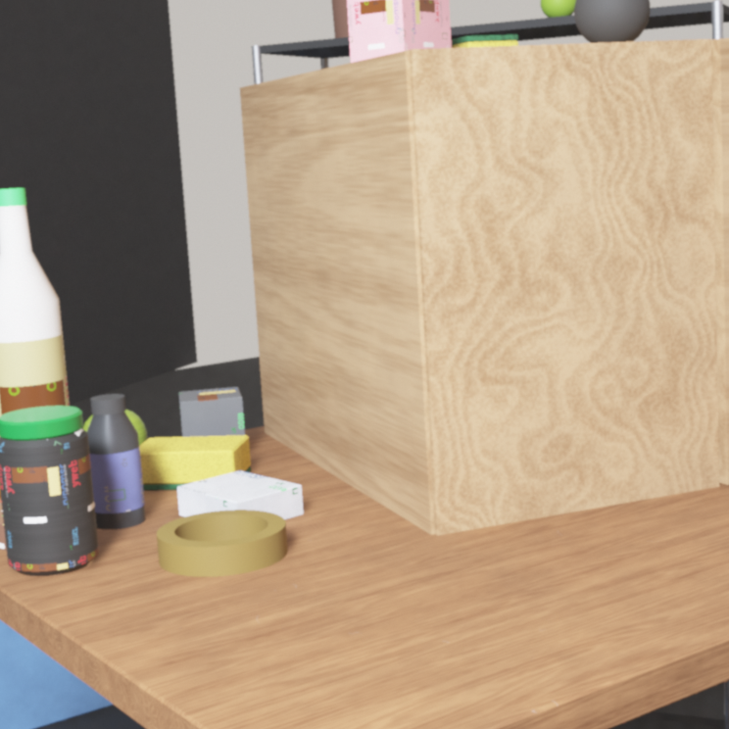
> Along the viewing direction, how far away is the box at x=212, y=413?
141.5 cm.
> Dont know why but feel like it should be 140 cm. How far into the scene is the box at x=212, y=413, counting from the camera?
141.5 cm.
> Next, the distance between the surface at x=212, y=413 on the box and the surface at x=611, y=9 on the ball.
58.3 cm.
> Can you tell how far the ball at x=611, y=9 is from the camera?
115.4 cm.
